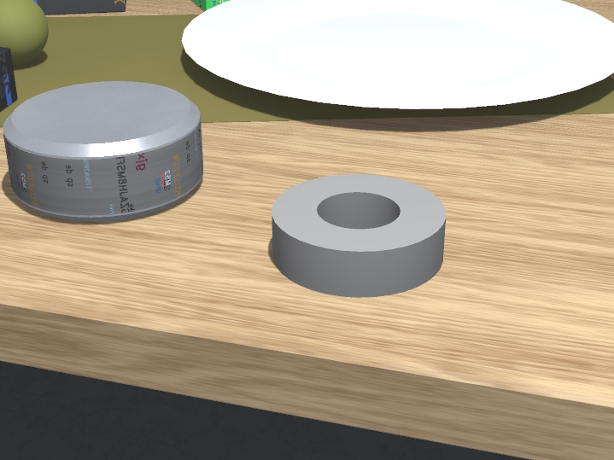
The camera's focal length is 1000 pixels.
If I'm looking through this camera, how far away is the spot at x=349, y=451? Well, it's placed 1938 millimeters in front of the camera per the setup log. 1938 millimeters
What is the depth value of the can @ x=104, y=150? 479 millimeters
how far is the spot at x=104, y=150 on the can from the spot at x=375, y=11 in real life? 397 millimeters
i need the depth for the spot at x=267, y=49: 725 millimeters
